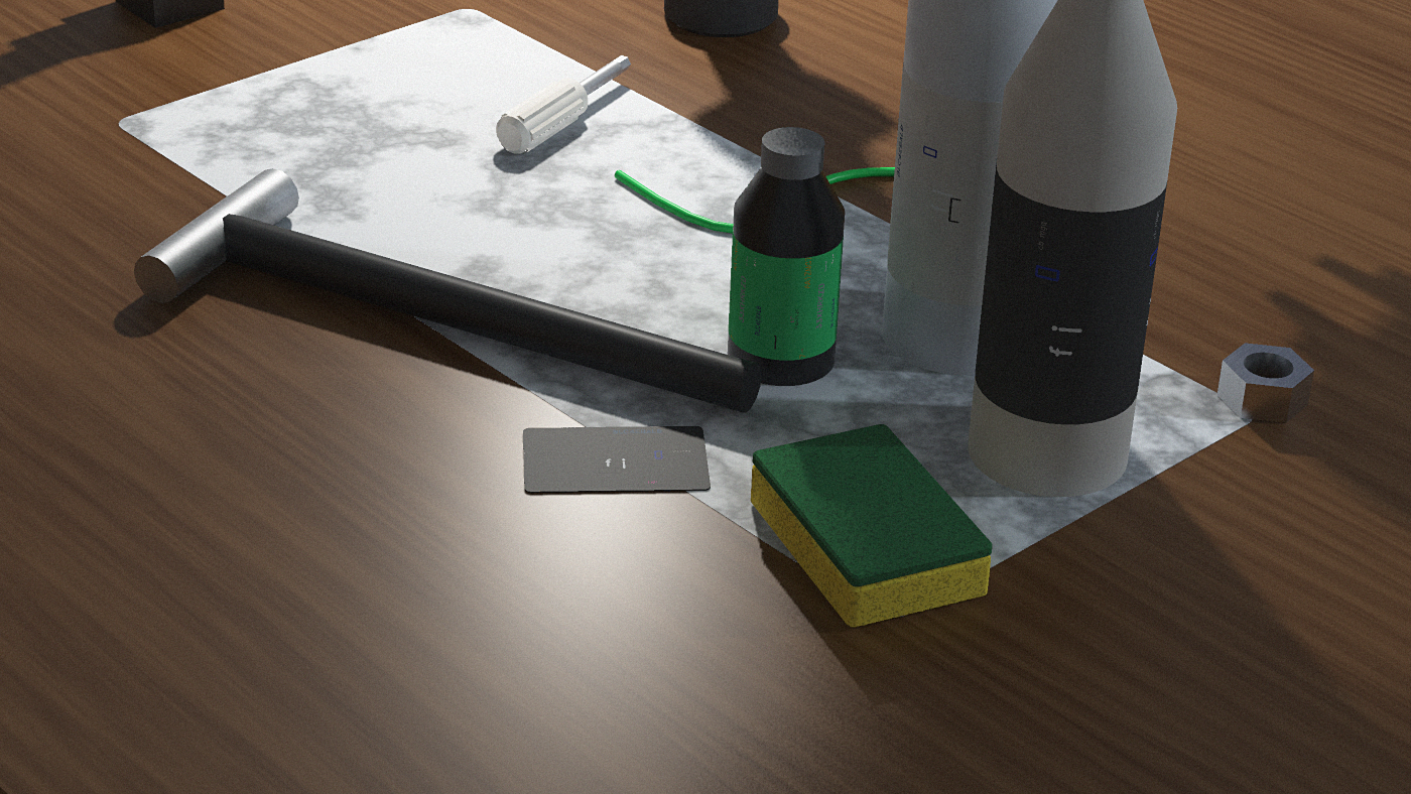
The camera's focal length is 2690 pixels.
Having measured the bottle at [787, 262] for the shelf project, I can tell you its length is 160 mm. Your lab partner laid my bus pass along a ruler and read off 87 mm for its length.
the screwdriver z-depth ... 1910 mm
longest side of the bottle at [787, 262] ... 160 mm
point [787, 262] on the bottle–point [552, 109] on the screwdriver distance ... 364 mm
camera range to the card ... 1575 mm
